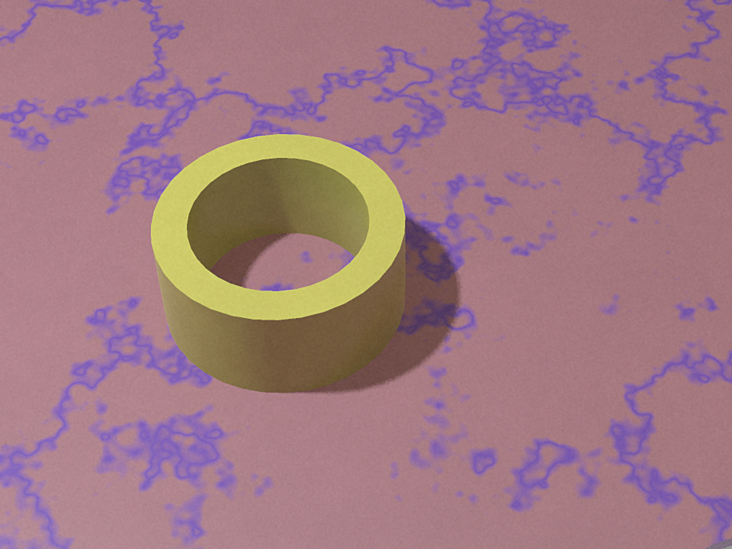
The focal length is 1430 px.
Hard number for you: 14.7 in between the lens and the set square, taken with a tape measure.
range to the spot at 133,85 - 28.6 in
